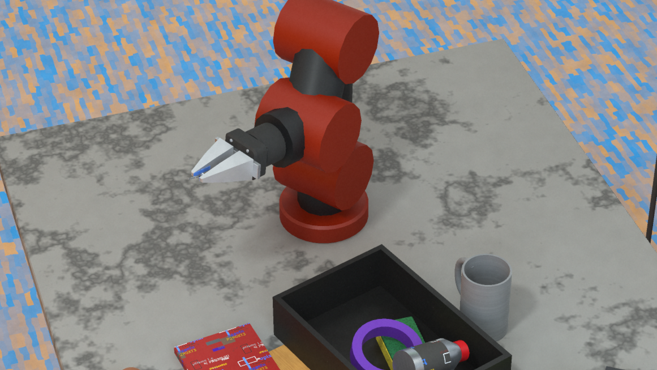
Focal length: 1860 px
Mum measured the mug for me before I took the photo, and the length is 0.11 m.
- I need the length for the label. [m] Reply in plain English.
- The longest visible dimension of the mug is 0.11 m.
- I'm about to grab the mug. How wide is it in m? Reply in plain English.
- For the mug, the width is 0.07 m.
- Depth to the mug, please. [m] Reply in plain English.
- Seen from the camera, the mug lies at a depth of 2.74 m.
